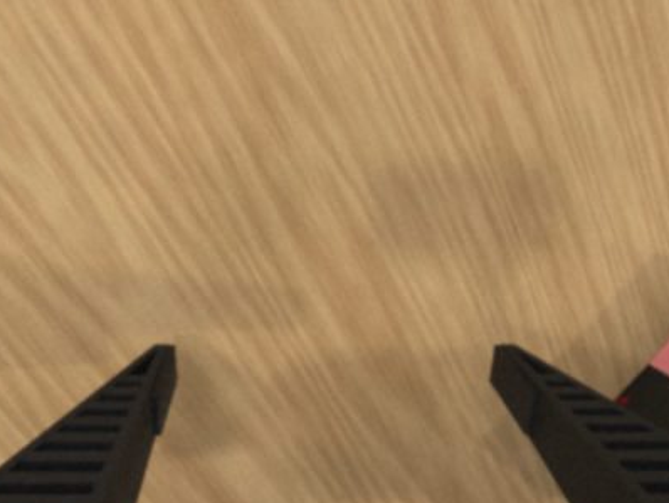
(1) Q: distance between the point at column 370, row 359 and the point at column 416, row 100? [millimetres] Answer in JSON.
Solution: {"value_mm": 97}
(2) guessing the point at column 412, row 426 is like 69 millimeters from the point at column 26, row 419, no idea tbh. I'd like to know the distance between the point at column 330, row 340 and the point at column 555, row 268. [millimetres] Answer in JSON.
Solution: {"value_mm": 95}
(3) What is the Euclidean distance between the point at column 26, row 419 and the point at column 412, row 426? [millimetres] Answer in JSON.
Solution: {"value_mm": 144}
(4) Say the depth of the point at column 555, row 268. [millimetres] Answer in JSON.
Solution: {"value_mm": 210}
